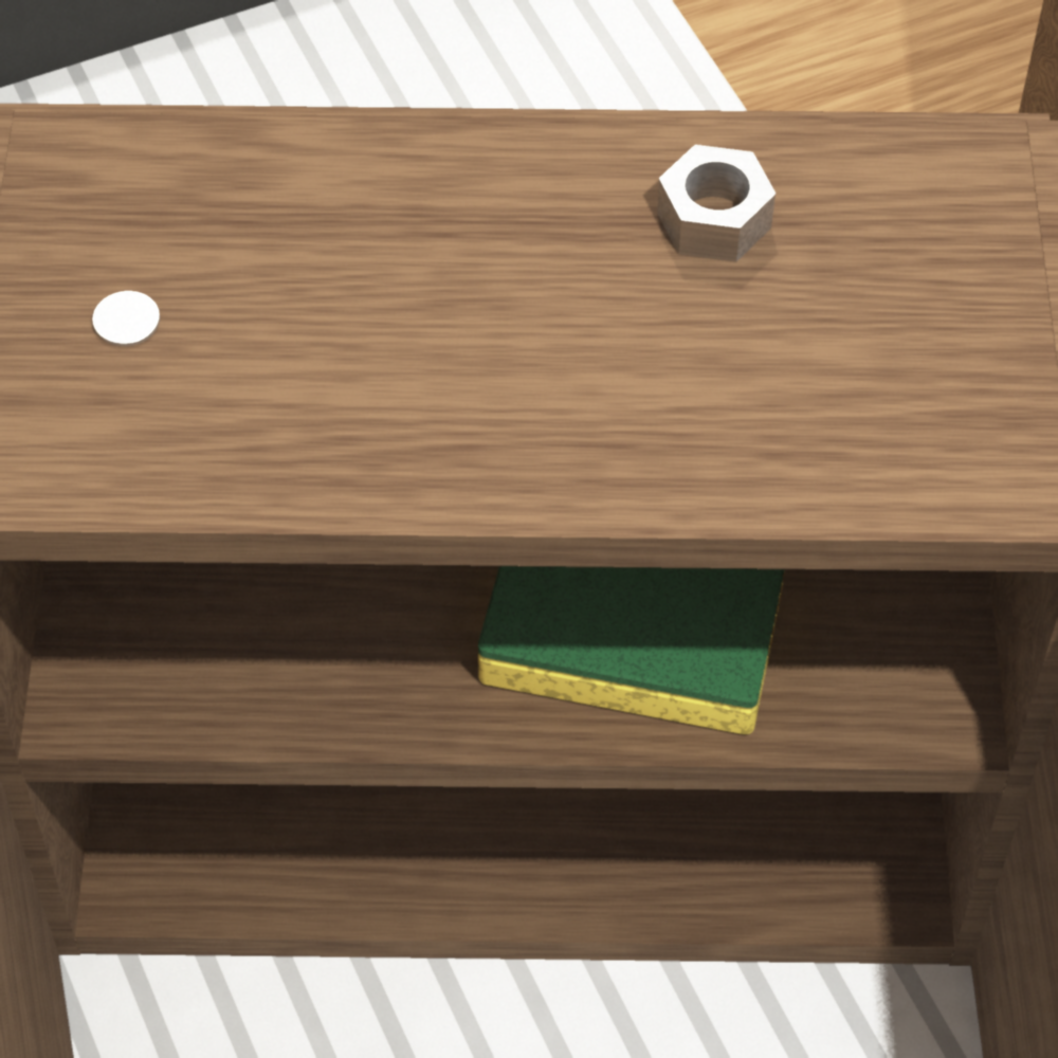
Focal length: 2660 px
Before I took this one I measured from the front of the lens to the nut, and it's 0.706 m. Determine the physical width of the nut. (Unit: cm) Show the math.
Depth = 70.6 cm (as stated)
Edges: (658, 196), (772, 210)
Span in the image = sqrt((772 - 658)**2 + (210 - 196)**2) = 115 px
True span = depth * span in the image / focal length = 70.6 * 115 / 2660 = 3.1 cm
